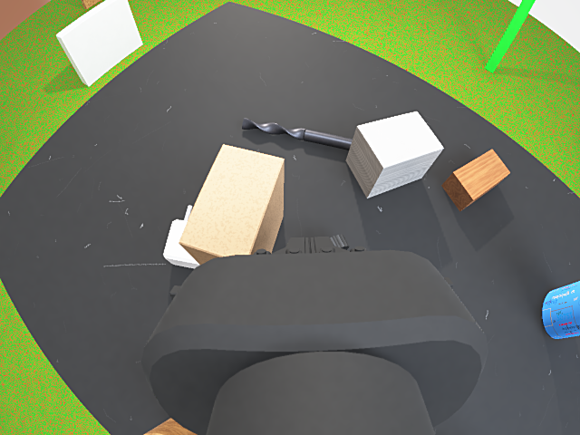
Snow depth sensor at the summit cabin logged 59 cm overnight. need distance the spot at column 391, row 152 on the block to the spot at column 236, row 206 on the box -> 13.3 cm
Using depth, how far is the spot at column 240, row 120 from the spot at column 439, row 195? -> 21.5 cm
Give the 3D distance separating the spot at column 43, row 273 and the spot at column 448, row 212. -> 40.6 cm
